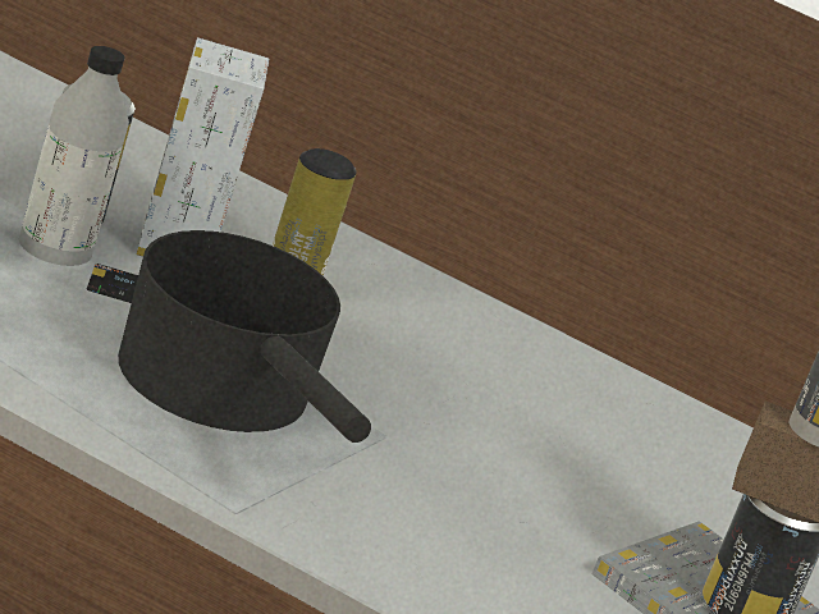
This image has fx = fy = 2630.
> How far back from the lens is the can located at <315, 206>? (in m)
~2.35 m
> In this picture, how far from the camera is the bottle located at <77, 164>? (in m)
~2.28 m
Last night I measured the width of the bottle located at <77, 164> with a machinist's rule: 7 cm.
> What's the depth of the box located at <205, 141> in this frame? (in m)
~2.51 m
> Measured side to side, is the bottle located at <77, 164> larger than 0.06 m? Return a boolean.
true
